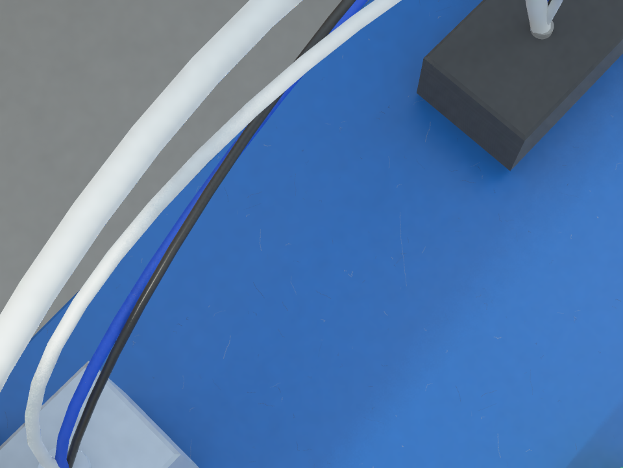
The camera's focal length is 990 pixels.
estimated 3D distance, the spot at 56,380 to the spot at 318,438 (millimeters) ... 158
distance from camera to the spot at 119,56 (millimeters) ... 1579
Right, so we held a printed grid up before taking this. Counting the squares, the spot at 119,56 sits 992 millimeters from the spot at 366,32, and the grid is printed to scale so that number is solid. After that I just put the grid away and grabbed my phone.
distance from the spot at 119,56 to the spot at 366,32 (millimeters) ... 992
